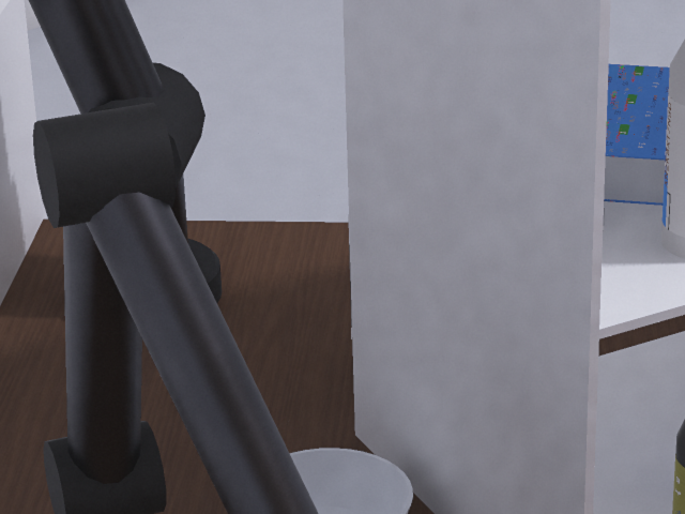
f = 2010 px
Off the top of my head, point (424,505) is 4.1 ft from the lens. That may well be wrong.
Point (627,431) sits 5.1 ft from the camera.
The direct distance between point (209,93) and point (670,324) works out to 7.6 ft.
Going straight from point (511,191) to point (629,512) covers 1 ft.
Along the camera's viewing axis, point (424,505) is 4.8 ft out.
